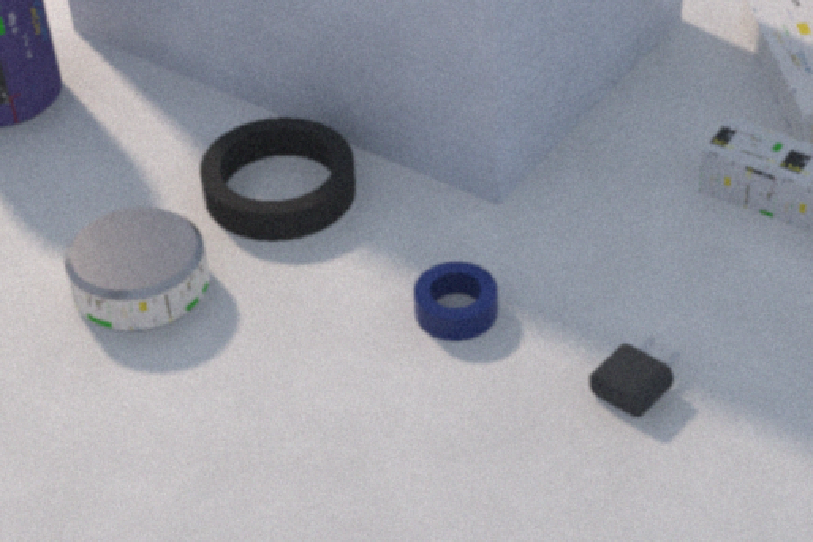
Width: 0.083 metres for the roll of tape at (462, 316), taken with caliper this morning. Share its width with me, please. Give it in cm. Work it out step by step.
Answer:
Physical span ≈ 8.3 cm (your figure)
There's nothing to calculate: the width is 8.3 cm.
